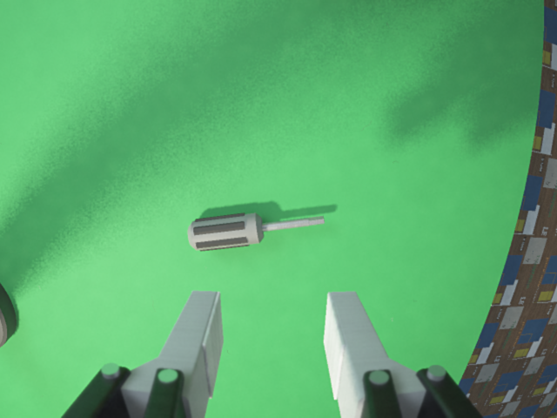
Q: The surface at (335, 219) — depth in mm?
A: about 240 millimeters
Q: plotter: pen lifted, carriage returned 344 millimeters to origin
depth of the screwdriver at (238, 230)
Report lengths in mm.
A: about 221 millimeters
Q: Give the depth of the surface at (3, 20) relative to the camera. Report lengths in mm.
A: about 190 millimeters
